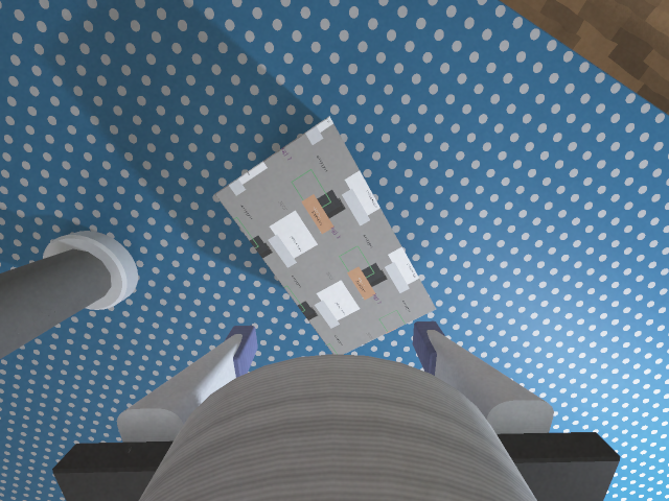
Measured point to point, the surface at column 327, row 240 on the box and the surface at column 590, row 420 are 473 millimeters apart.
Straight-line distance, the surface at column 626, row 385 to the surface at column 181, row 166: 614 millimeters.
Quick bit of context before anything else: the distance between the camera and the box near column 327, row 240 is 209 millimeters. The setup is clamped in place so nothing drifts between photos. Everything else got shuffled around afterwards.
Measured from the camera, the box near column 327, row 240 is 209 millimeters away.
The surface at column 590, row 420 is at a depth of 376 millimeters.
